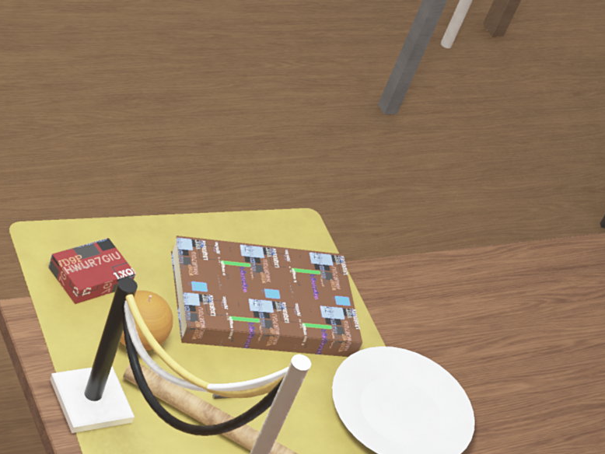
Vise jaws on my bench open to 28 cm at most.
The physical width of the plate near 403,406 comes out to 19 cm.
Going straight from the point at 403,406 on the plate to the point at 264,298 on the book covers 23 cm.
